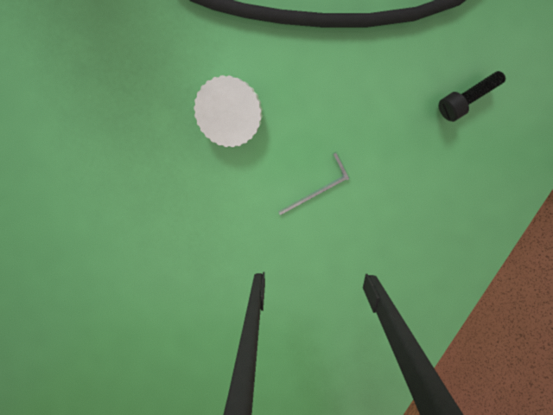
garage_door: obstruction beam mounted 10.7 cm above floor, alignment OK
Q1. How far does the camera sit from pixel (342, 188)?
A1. 17.1 cm

